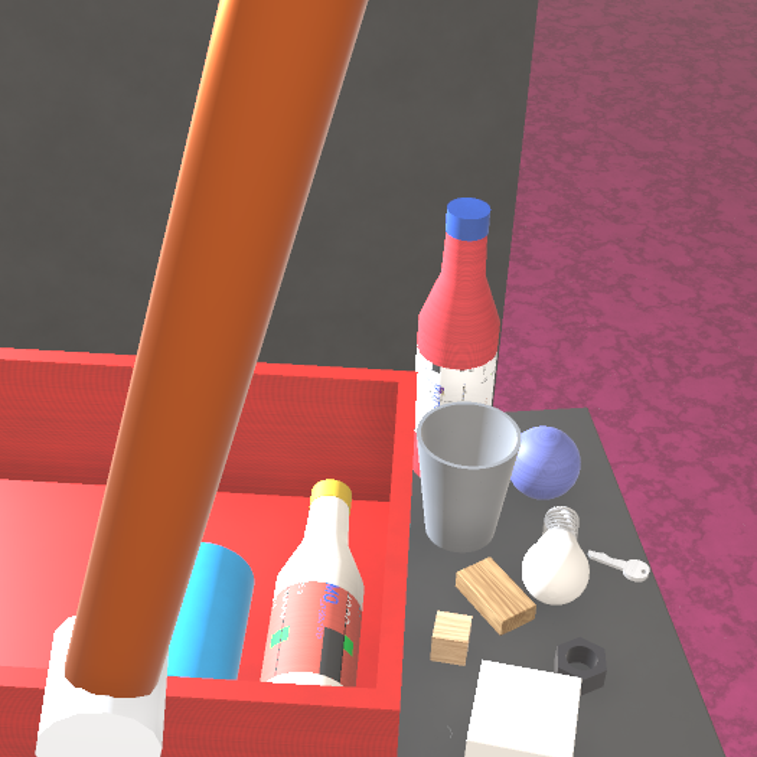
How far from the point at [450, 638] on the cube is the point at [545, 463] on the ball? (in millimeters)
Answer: 172 millimeters
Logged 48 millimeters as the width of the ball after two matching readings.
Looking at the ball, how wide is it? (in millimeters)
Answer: 48 millimeters
